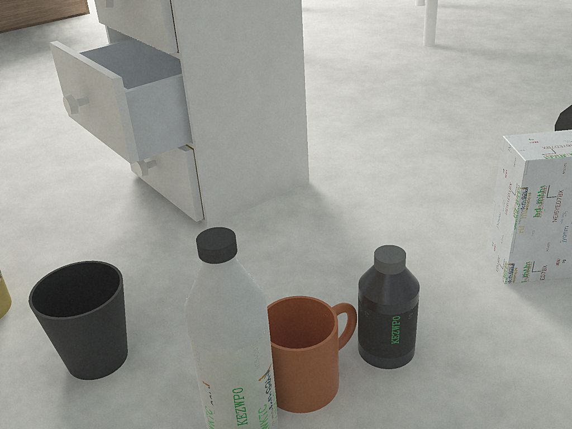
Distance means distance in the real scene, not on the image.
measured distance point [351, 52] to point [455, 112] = 417 millimetres
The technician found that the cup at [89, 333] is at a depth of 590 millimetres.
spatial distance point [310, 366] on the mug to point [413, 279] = 131 millimetres
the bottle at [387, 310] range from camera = 581 millimetres
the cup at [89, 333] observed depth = 590 millimetres
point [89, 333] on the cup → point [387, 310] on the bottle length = 287 millimetres
